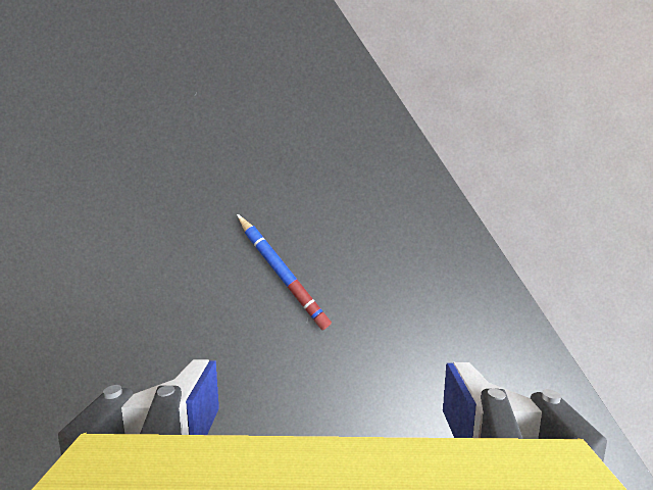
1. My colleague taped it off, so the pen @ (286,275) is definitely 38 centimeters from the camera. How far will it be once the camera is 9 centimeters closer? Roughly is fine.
It works out to 29 centimeters.
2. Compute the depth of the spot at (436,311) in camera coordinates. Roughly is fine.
The camera is 41 centimeters from the spot at (436,311).
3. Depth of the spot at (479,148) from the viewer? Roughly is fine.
97 centimeters from the camera.
